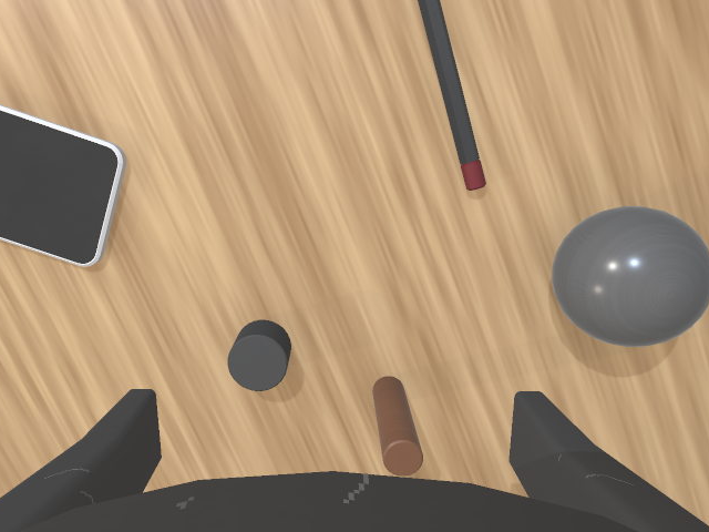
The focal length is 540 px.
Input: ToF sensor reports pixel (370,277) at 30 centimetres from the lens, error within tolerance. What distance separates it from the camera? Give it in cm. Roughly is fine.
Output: 30 centimetres
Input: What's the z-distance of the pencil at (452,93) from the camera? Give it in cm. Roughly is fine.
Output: 27 centimetres
